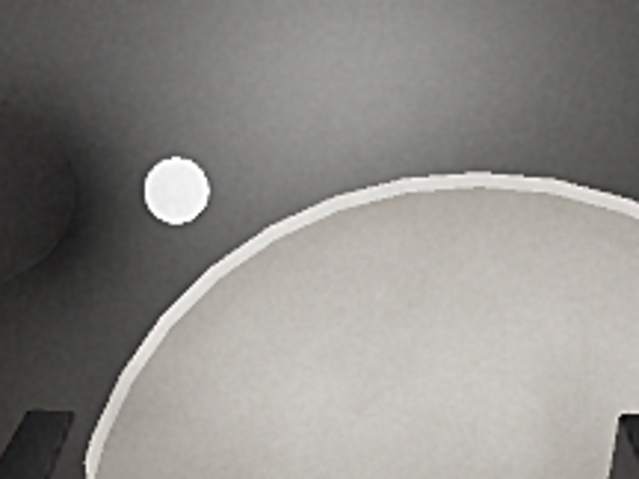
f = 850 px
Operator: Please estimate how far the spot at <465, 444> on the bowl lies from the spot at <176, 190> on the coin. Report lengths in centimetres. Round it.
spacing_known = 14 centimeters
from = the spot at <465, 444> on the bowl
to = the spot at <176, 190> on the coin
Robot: 14 centimeters.
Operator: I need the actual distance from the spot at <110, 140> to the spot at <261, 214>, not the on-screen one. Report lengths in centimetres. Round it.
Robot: Approx. 6 centimeters.
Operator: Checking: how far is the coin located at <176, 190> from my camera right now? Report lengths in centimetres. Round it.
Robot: Approx. 32 centimeters.
